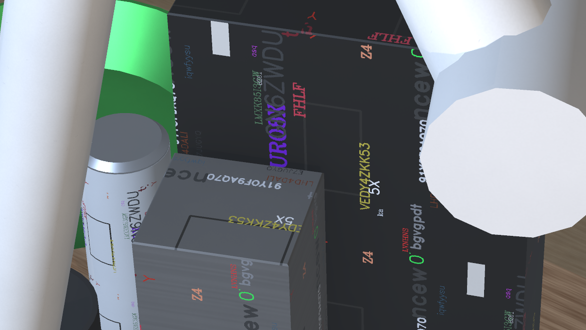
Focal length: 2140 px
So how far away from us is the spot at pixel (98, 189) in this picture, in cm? 118 centimeters
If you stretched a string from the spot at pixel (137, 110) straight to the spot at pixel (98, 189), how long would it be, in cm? 25 centimeters
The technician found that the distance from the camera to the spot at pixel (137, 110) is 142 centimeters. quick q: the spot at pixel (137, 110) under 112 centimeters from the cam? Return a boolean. false
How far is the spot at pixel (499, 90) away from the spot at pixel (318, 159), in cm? 43 centimeters
